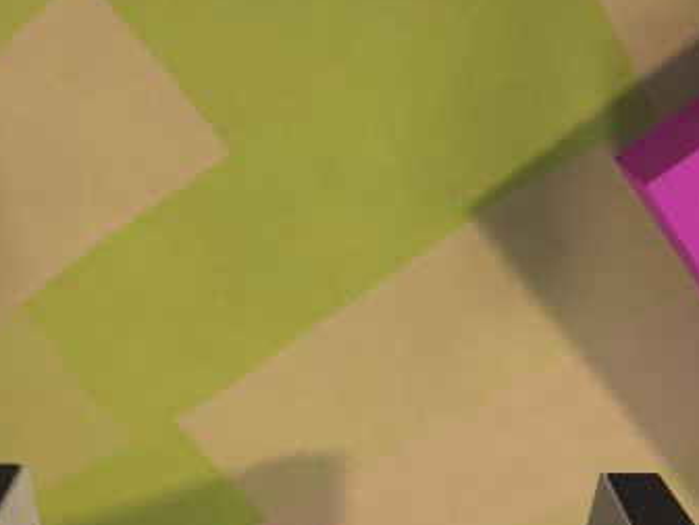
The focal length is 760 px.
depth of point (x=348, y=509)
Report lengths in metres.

0.141m

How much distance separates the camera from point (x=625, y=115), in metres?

0.113m

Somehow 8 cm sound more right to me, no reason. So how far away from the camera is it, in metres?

0.113m

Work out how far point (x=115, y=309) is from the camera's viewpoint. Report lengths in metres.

0.123m

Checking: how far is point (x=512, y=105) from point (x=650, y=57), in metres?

0.019m

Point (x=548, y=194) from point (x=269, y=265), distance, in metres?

0.044m

